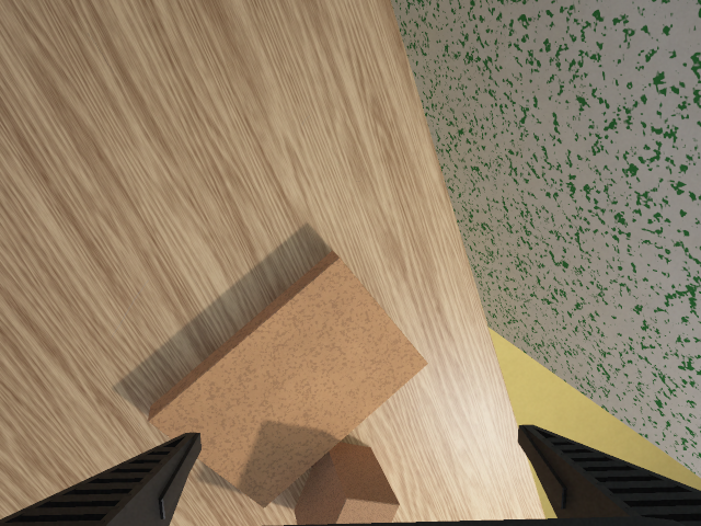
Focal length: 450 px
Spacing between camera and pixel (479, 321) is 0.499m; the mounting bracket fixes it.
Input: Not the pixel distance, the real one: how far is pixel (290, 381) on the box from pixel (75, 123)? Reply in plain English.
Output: A string stretched from pixel (290, 381) on the box to pixel (75, 123) would measure 0.276m.
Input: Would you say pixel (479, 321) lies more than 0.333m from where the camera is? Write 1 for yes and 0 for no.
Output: 1
